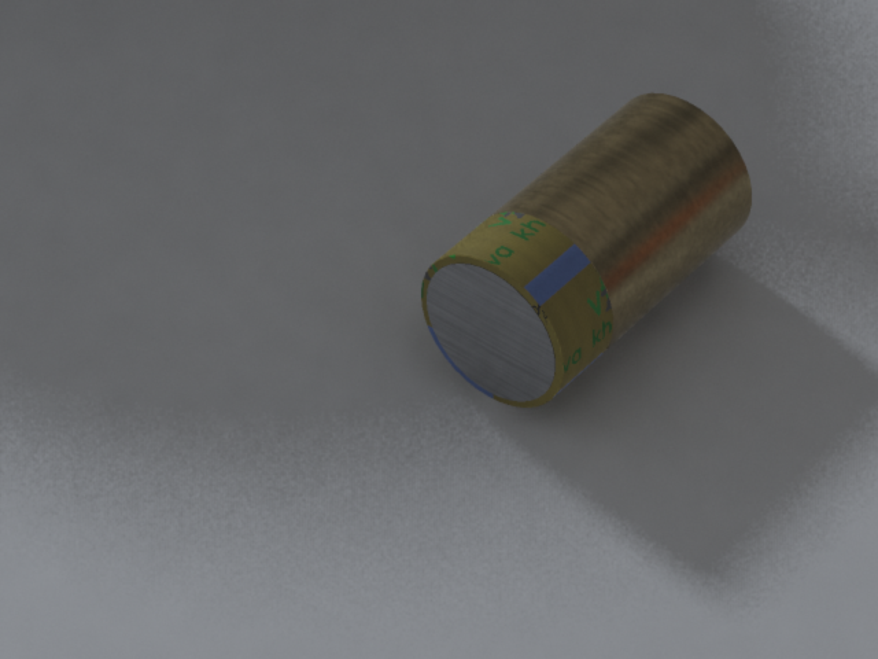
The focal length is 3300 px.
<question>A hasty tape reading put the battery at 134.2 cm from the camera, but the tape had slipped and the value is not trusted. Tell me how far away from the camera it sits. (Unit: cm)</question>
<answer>59.9 cm</answer>
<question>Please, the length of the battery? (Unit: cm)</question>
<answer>6.9 cm</answer>
